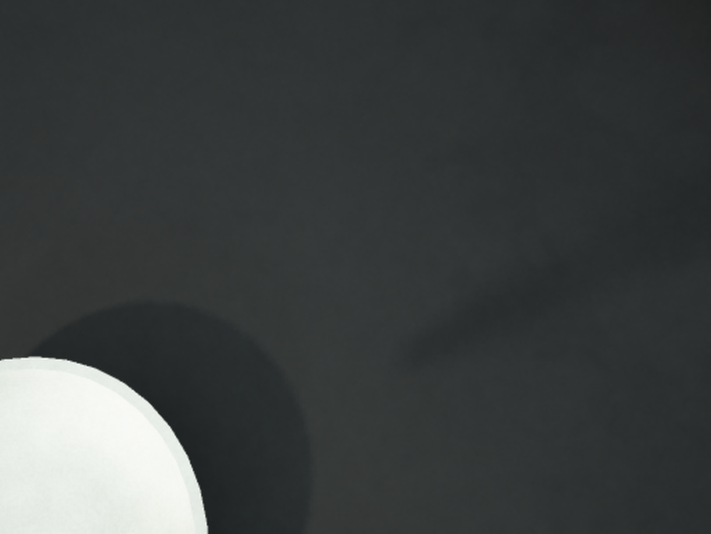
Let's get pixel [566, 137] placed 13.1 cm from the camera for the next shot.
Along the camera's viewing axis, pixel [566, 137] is 18 cm out.
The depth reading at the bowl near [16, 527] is 14 cm.
